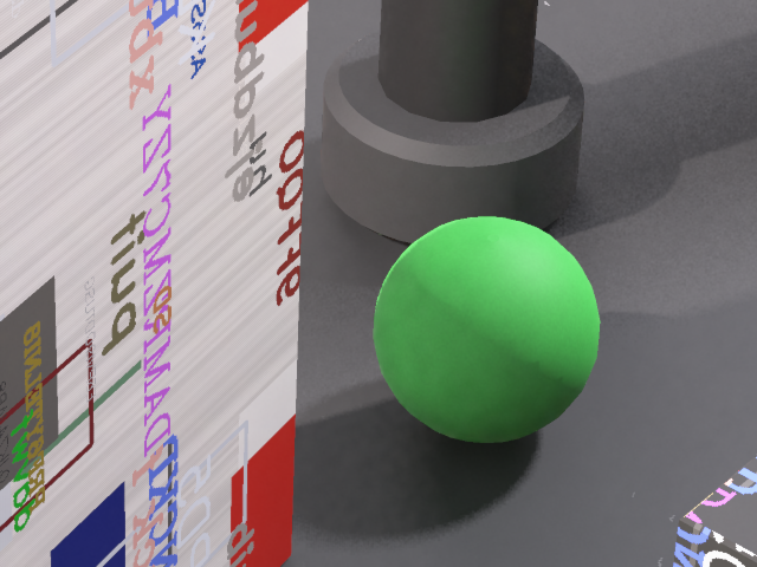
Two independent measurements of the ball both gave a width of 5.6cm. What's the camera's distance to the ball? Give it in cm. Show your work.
Real span = 5.6 cm (as stated)
Endpoints: (406, 409), (566, 249)
Span in pixels = sqrt((566 - 406)**2 + (409 - 249)**2) = 226 px
Focal length ~ 3320 px
Distance = focal length * real span / span in pixels = 3320 * 5.6 / 226 = 82.3 cm
